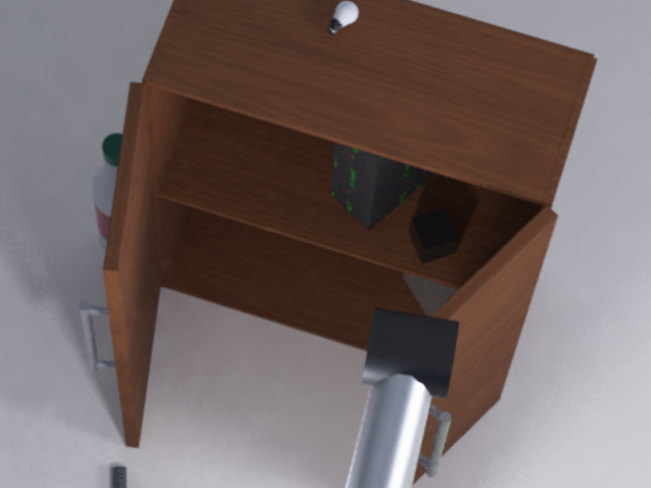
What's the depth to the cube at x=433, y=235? Estimated at 231 centimeters.
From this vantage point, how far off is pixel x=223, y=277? I'd say 258 centimeters.
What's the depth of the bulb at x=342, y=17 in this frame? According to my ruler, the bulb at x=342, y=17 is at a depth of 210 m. 210 m can't be right. It looks like about 214 centimeters.
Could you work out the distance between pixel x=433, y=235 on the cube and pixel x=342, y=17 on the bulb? Around 27 centimeters.
